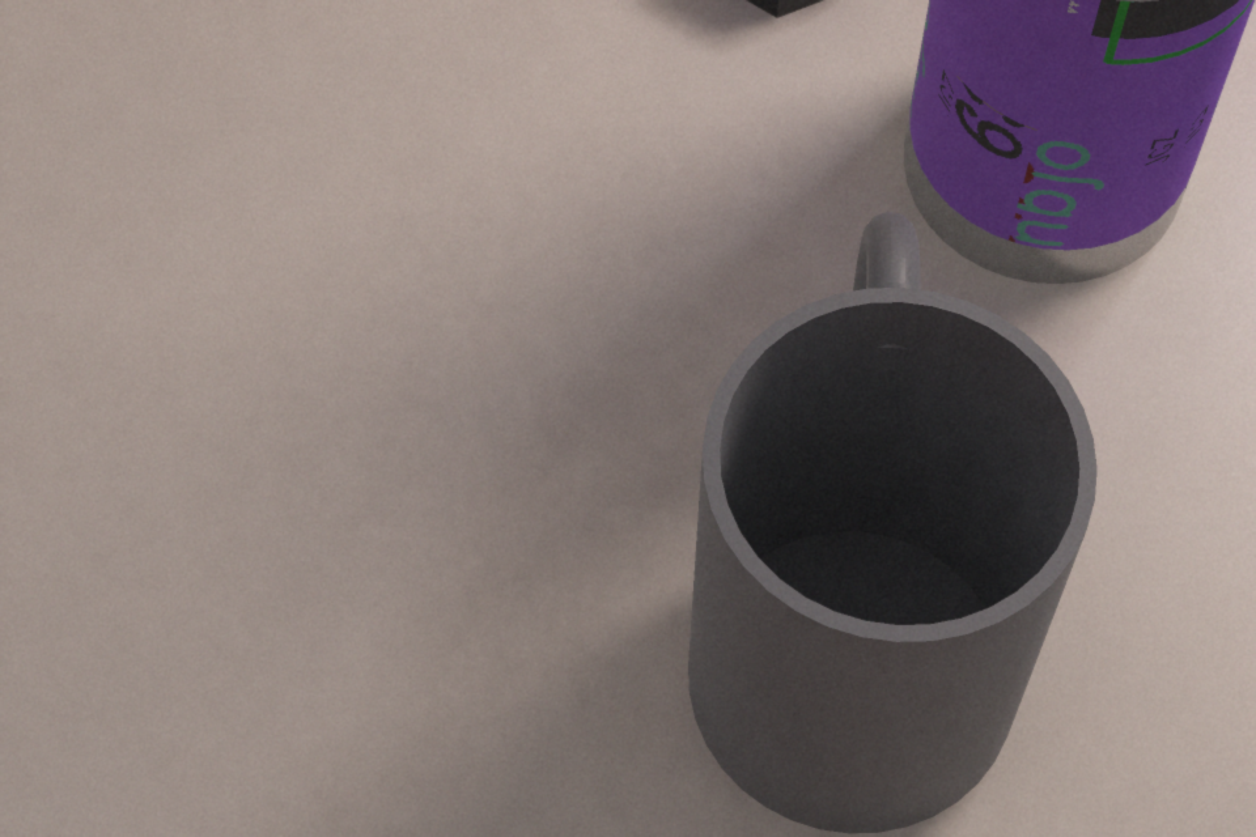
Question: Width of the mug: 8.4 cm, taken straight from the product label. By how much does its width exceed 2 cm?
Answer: 6.4 cm.

